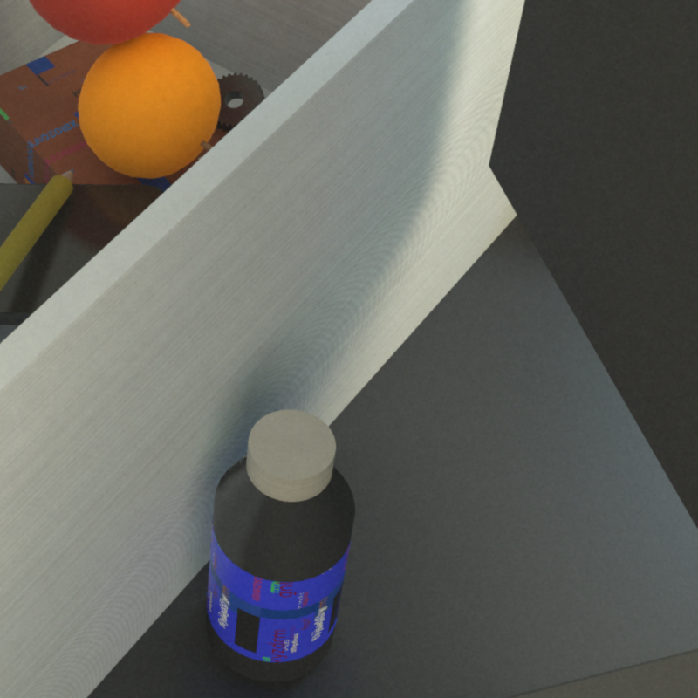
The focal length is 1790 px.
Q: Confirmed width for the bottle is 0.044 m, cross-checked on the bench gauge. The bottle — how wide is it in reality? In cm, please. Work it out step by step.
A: Real span ≈ 4.4 cm (given)
Answer: 4.4 cm
